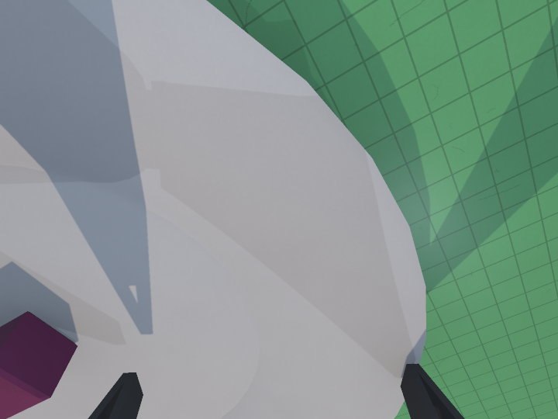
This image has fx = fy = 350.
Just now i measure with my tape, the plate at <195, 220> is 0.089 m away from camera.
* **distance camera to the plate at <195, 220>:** 0.089 m
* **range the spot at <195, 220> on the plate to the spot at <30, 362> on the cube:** 0.063 m
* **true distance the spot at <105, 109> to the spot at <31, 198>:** 0.036 m
